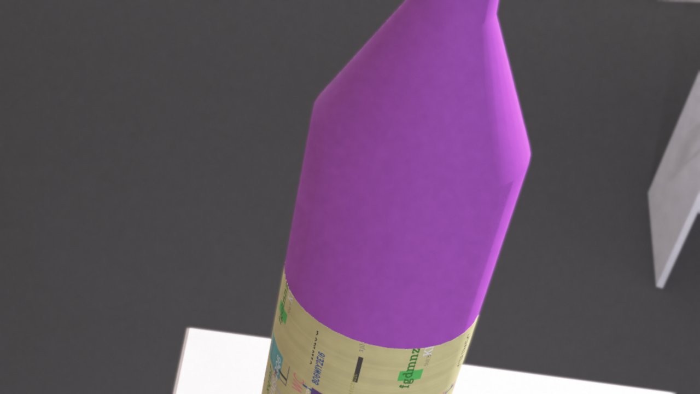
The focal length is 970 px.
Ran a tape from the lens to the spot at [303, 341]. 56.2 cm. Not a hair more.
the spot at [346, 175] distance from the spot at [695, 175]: 256.8 cm
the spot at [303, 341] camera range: 56.2 cm
